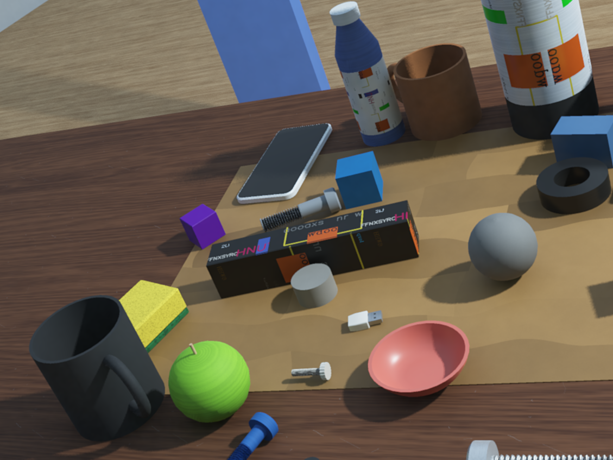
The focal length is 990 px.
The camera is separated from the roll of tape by 870 mm.
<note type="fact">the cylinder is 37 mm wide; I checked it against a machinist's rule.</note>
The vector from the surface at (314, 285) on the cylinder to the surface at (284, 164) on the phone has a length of 273 mm.
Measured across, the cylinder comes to 37 mm.
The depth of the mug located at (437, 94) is 1048 mm.
